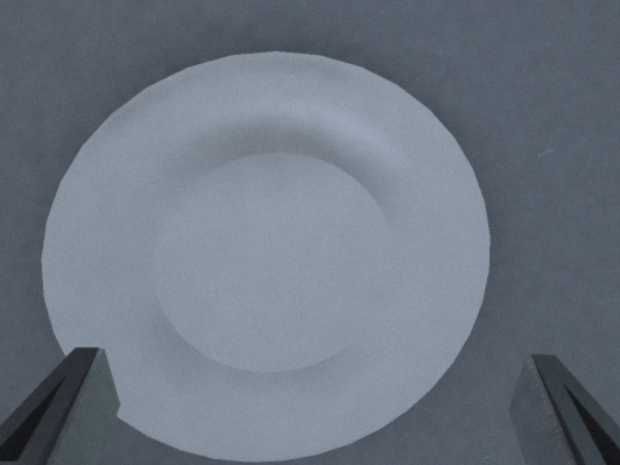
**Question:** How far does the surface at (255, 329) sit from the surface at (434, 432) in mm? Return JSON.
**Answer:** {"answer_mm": 116}

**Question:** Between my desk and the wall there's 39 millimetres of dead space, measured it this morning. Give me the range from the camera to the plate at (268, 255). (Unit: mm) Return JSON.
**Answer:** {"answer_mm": 236}

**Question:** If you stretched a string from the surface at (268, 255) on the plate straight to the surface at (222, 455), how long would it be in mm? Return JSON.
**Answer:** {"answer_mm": 95}

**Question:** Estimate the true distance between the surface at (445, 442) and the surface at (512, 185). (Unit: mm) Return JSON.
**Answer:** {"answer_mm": 141}

